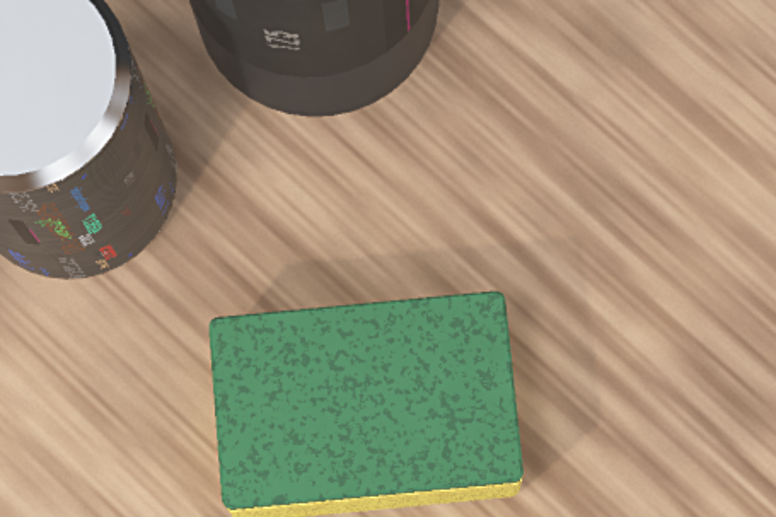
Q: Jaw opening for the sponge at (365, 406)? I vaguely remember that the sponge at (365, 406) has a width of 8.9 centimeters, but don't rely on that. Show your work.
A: Distance ≈ 65.8 cm
Endpoints: (355, 303), (374, 509)
Span in pixels = √((374 - 355)² + (509 - 303)²) = 207 px
Focal length ≈ 1980 px
Actual span = distance · span in pixels / focal length = 65.8 · 207 / 1980 = 6.9 cm
